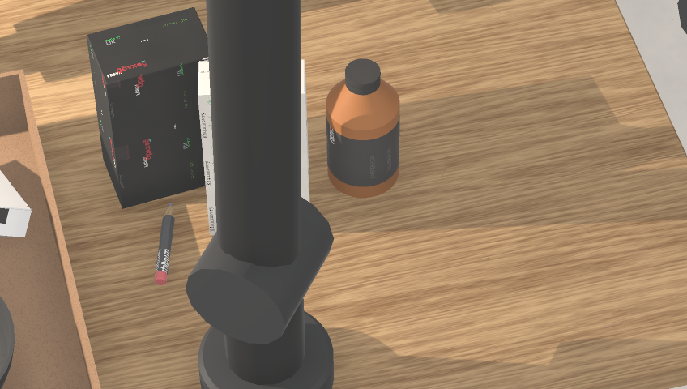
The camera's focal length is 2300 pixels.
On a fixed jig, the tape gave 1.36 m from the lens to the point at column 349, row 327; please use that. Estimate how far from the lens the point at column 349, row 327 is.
1.36 m
